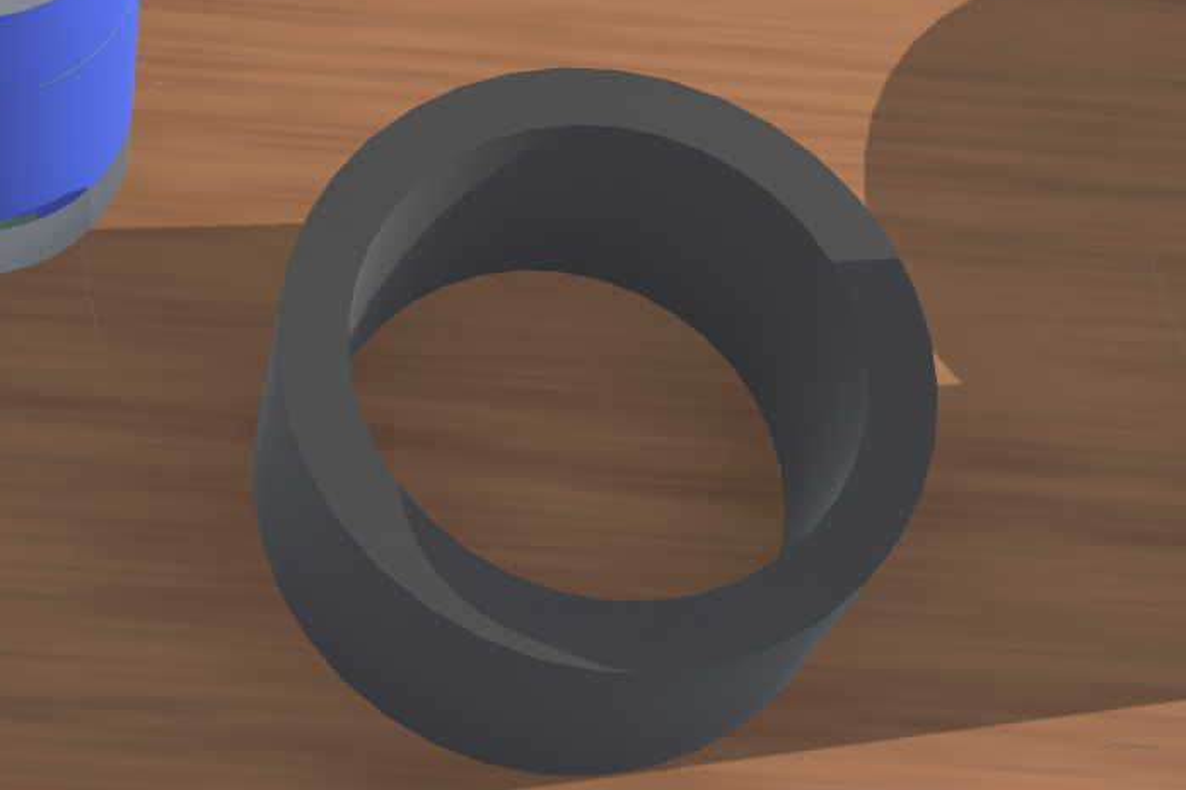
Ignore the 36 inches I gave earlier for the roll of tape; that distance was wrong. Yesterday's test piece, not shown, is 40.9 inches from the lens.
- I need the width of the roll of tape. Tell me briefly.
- Maybe 3.7 inches.
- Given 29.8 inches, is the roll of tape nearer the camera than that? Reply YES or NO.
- YES
